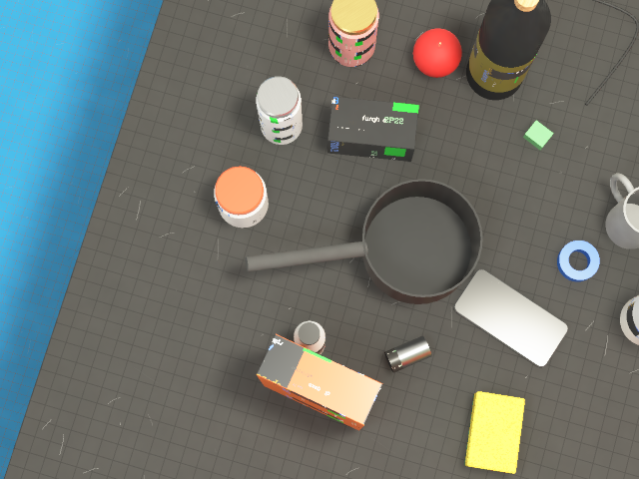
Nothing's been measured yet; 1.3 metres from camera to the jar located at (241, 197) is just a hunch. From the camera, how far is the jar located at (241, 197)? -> Approx. 1.8 metres.
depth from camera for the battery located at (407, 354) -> Approx. 1.8 metres.
